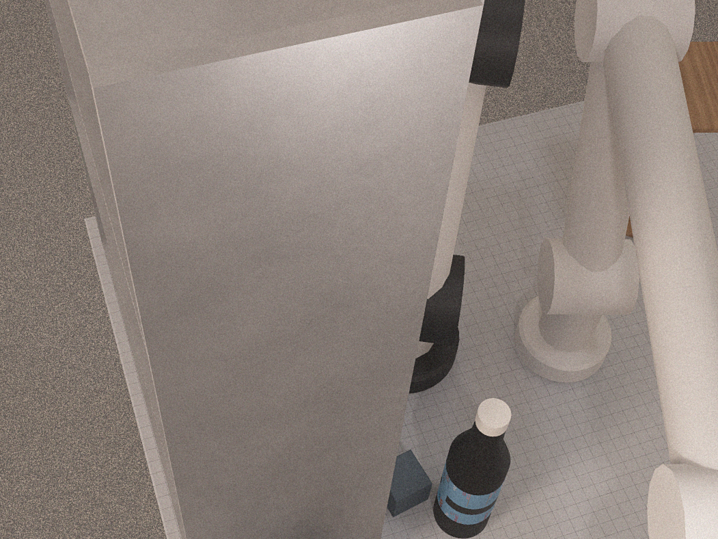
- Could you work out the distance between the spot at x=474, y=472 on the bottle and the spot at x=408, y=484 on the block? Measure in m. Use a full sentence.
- The straight-line distance between the spot at x=474, y=472 on the bottle and the spot at x=408, y=484 on the block is 0.125 metres.
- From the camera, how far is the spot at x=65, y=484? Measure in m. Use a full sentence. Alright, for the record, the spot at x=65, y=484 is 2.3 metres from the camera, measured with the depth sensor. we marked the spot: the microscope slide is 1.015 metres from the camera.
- The camera is separated from the spot at x=65, y=484 by 2.3 metres.
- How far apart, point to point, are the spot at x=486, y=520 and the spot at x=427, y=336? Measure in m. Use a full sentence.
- The straight-line distance between the spot at x=486, y=520 and the spot at x=427, y=336 is 0.212 metres.
